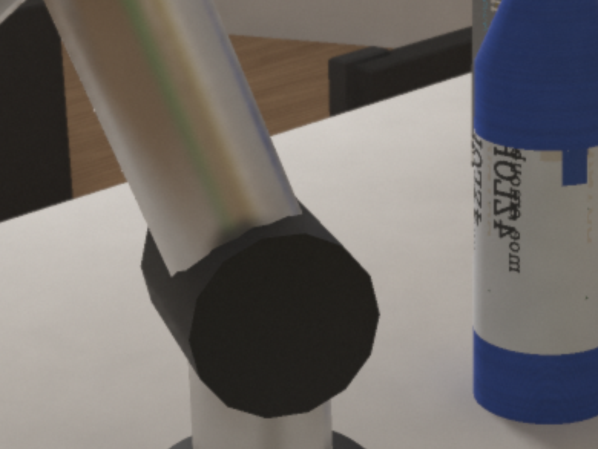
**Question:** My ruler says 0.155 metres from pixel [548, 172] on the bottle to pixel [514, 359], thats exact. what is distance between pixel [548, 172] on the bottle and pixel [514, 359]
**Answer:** 0.155 metres

